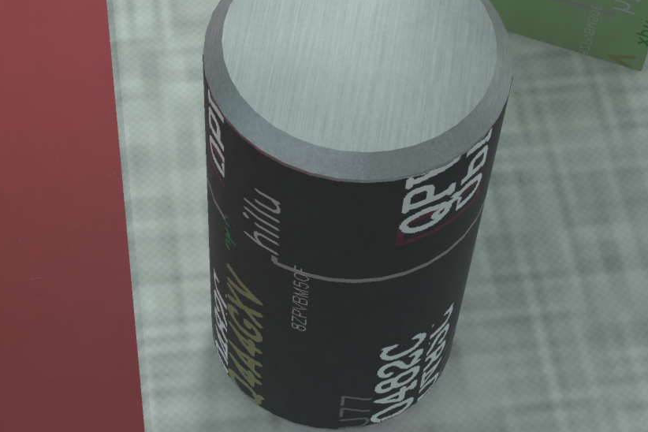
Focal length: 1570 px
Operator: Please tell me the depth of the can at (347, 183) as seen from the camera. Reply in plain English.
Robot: Measured from the camera, the can at (347, 183) is 31.7 cm away.
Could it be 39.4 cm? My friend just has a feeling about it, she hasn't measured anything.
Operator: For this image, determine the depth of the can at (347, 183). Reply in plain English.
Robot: The camera is separated from the can at (347, 183) by 31.7 cm.
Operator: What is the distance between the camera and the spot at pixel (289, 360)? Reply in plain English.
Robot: In camera coordinates, the spot at pixel (289, 360) has a depth of 38.4 cm.
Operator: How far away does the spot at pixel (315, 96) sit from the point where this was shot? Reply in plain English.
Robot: Along the camera's viewing axis, the spot at pixel (315, 96) is 32.2 cm out.
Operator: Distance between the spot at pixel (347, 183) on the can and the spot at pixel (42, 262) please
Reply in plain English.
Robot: Taking depth into account, the spot at pixel (347, 183) on the can and the spot at pixel (42, 262) are 98.4 cm apart.
